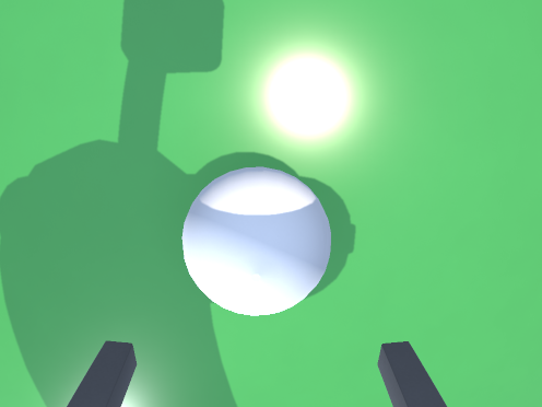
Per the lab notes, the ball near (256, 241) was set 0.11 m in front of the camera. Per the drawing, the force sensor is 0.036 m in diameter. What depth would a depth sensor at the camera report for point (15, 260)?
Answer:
0.165 m.
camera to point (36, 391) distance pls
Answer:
0.195 m.
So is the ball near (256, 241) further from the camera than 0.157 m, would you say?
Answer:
No.
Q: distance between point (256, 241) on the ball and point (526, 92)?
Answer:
0.137 m.
